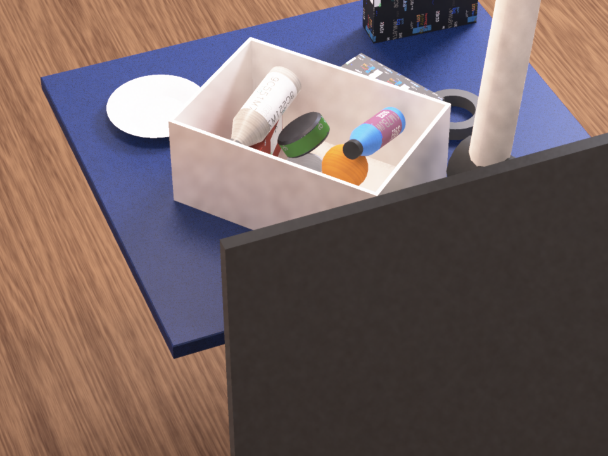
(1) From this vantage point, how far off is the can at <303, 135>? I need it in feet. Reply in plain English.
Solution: It's about 9.5 feet away.
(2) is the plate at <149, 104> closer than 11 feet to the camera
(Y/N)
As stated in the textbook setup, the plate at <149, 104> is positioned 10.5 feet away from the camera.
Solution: Y.
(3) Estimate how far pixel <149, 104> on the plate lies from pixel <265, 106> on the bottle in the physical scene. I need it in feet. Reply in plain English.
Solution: It comes to 1.1 feet.
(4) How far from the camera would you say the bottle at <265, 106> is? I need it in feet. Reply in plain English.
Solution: It's 9.6 feet away.
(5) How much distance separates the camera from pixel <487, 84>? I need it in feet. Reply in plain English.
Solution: Depth: 9.1 feet.
